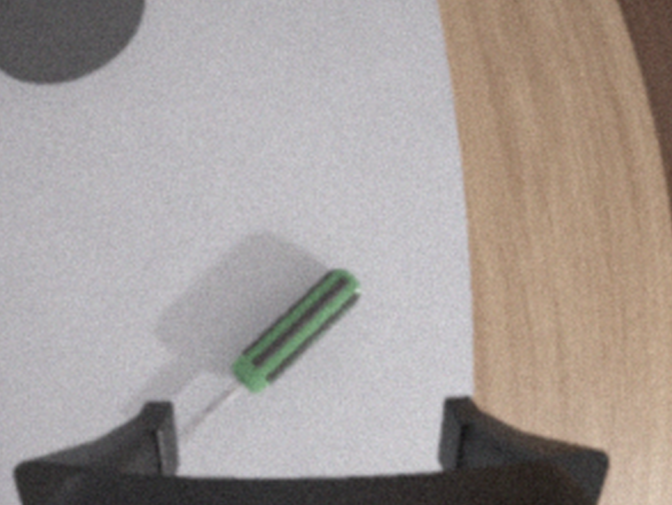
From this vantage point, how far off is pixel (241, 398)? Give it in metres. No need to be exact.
About 0.25m

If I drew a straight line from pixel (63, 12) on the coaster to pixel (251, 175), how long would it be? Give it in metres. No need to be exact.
About 0.14m

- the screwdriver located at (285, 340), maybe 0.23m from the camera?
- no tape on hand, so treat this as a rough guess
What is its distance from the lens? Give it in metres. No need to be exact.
About 0.24m

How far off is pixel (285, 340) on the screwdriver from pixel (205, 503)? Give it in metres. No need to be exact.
About 0.18m

